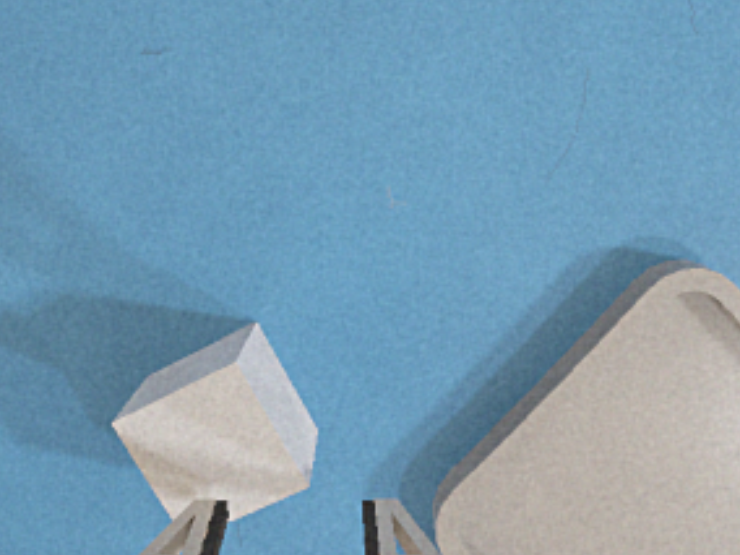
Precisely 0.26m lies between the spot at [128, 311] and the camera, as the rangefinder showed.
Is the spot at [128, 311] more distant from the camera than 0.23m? Yes.
